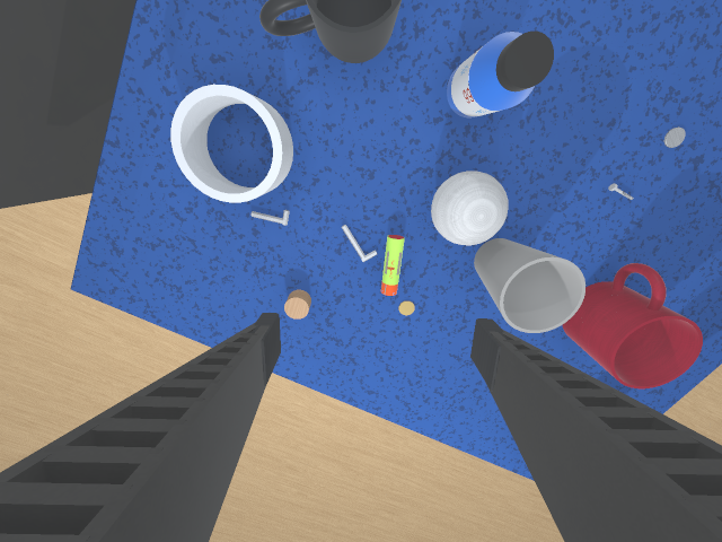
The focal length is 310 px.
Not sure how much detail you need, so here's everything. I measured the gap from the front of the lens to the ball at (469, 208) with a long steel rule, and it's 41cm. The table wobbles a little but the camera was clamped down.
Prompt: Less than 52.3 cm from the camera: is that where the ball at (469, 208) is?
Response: yep

